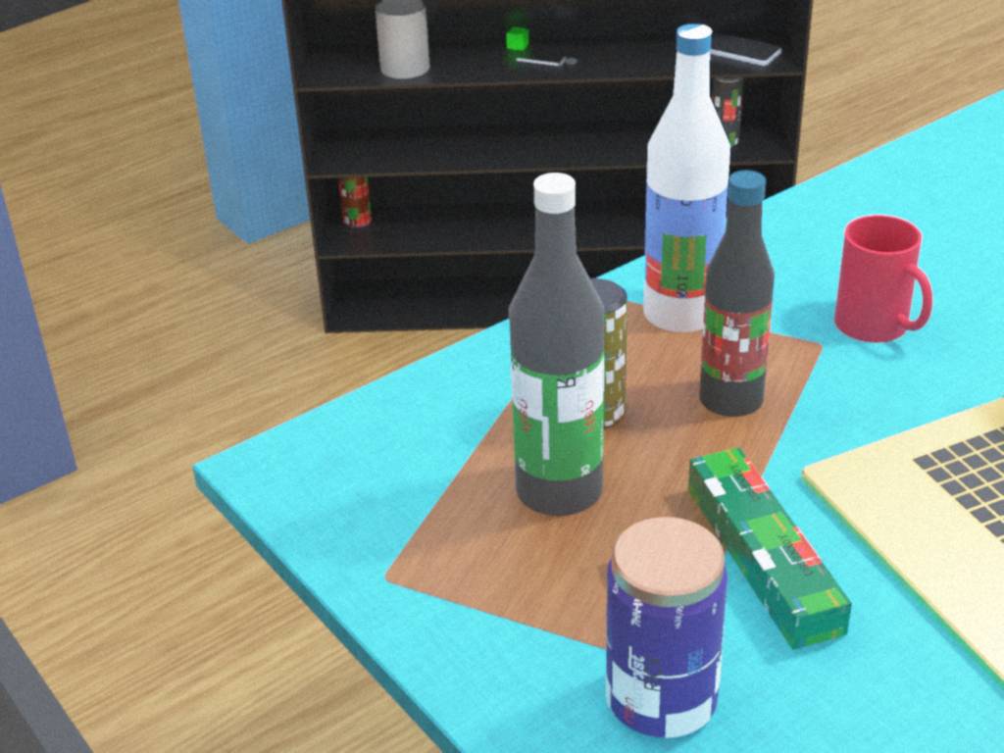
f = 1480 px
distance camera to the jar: 992mm.
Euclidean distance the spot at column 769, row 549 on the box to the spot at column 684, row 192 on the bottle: 374mm.
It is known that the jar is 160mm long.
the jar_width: 80mm.
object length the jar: 160mm.
